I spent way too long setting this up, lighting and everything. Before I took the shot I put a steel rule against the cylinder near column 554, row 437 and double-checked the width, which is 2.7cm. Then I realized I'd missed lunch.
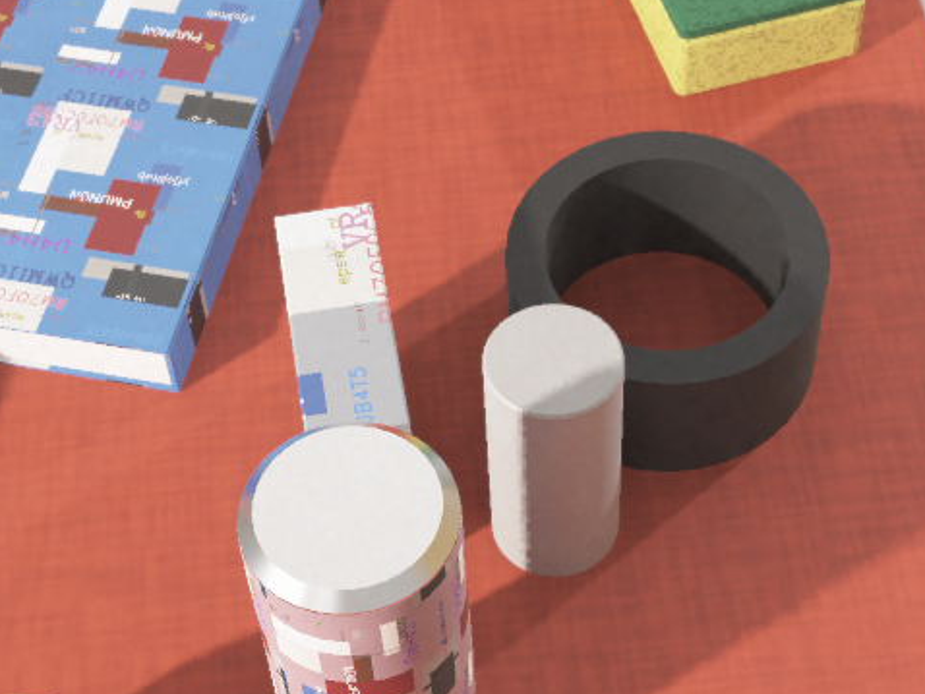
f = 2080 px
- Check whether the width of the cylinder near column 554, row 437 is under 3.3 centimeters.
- yep
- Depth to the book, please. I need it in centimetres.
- approximately 53.1 centimeters
